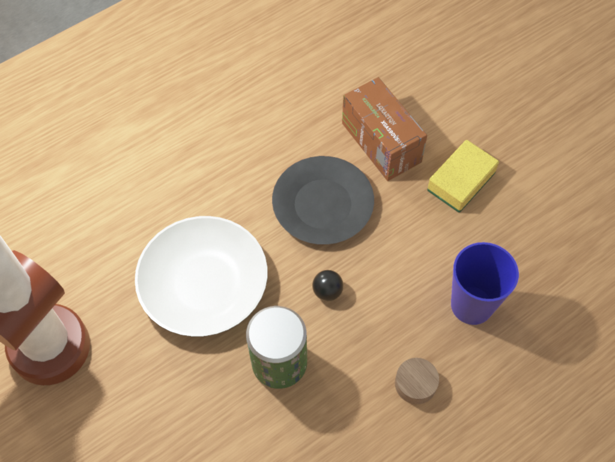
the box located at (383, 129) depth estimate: 1.22 meters
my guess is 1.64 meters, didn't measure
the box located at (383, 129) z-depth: 1.22 meters
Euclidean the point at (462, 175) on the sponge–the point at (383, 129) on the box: 0.13 meters
